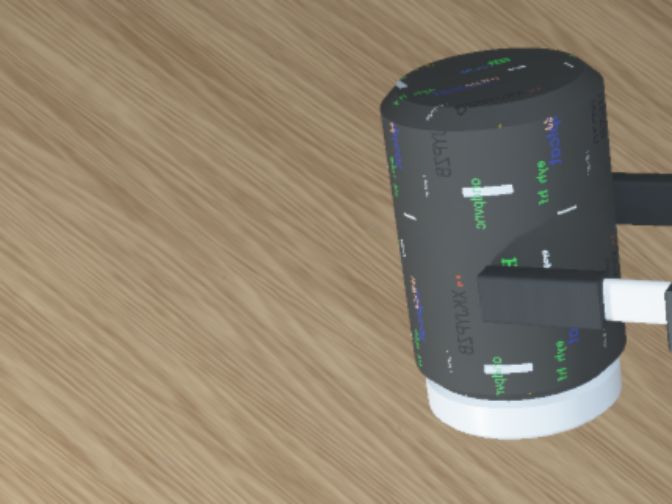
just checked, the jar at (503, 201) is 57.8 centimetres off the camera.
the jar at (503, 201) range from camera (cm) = 57.8
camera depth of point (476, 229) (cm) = 58.4
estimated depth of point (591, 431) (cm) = 90.1
